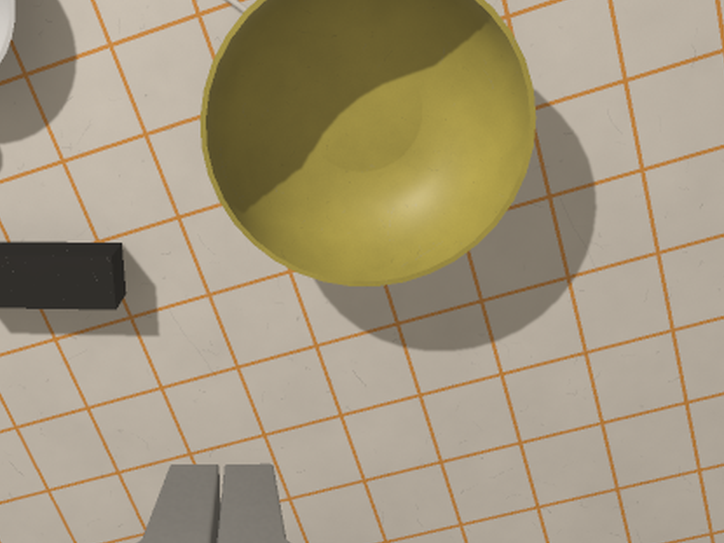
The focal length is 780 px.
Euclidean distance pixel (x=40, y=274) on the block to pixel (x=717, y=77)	413 millimeters
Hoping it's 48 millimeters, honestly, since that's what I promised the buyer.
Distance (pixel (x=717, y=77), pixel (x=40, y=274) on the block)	413 millimeters
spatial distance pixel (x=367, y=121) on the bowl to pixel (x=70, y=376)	263 millimeters
